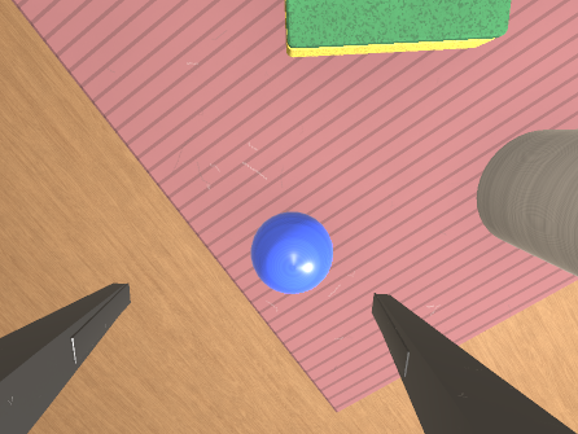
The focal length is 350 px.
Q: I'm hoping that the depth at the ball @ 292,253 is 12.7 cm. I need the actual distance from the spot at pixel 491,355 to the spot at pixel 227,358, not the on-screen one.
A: Close to 96.6 cm.
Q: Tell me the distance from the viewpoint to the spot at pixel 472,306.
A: Maybe 22.9 cm.
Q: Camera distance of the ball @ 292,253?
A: Looks like 17.1 cm.
